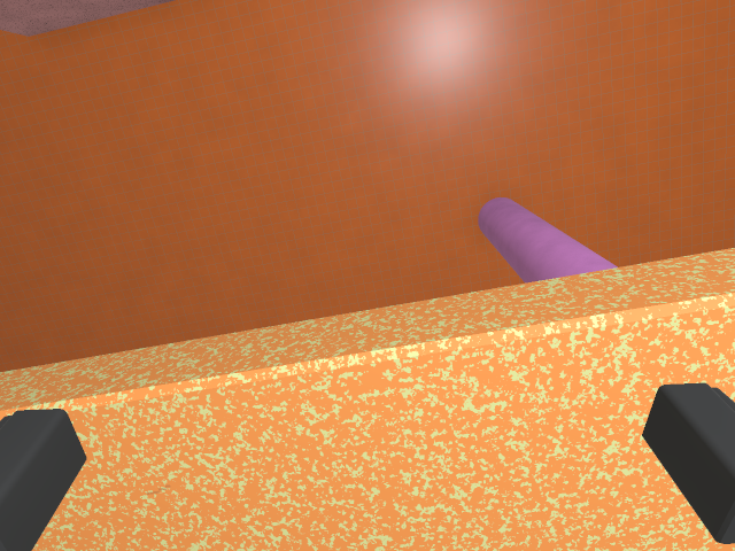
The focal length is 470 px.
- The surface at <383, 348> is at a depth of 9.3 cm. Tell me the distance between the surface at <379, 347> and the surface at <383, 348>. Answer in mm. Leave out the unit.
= 1
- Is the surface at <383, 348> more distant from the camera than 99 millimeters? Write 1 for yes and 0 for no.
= 0
